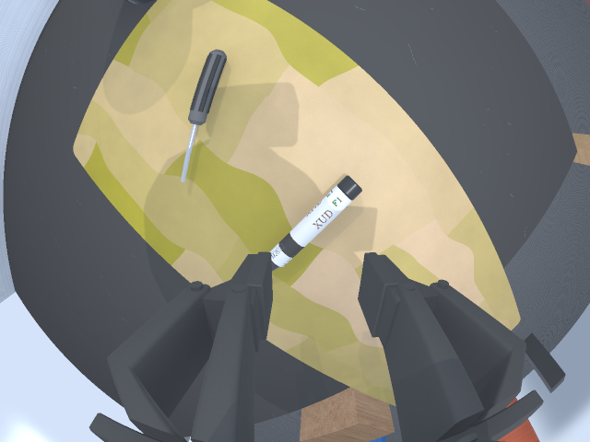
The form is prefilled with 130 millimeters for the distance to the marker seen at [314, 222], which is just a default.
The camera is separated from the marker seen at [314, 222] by 160 millimeters.
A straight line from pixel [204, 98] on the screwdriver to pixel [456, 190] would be 210 millimeters long.
